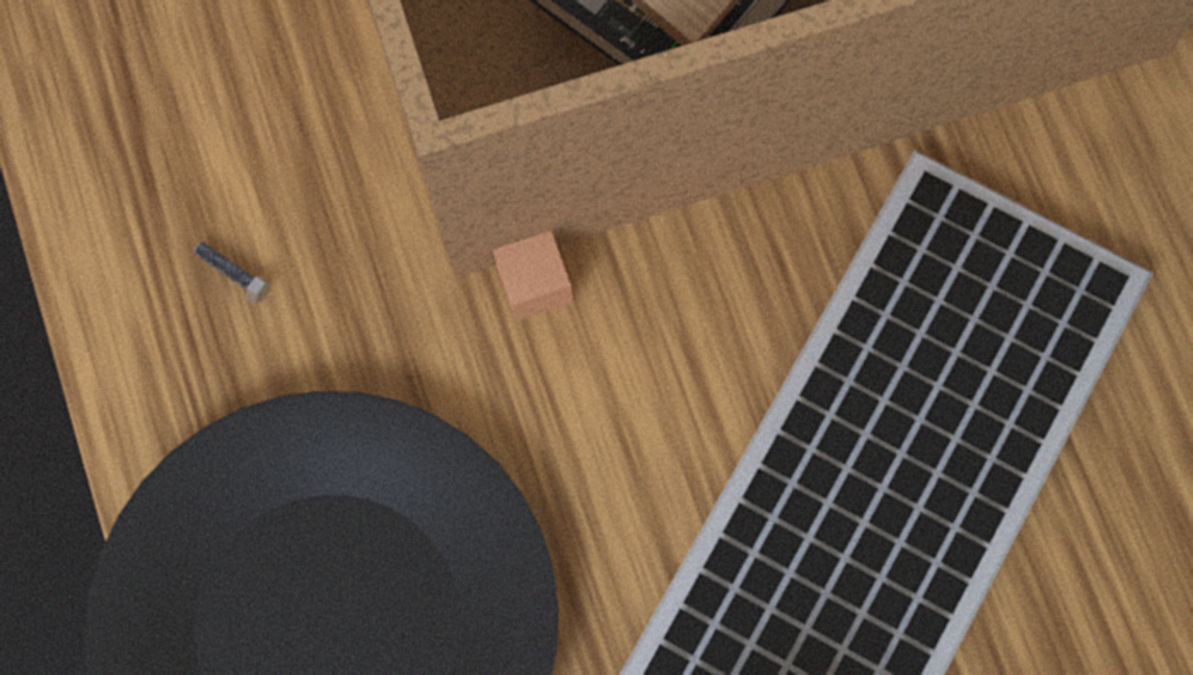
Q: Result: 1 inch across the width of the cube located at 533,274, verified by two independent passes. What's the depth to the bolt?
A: ~32 inches.
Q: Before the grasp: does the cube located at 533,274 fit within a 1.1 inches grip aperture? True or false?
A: True.
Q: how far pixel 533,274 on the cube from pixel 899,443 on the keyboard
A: ~6.5 inches.
